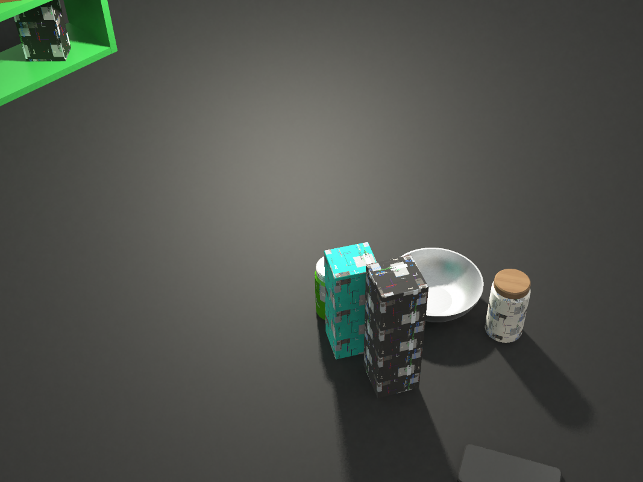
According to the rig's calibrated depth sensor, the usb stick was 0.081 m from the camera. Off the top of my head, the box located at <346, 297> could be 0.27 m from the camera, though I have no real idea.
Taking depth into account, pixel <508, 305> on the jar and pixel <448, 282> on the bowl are 0.18 m apart.
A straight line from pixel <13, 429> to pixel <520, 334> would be 0.83 m long.
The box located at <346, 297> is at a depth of 1.33 m.
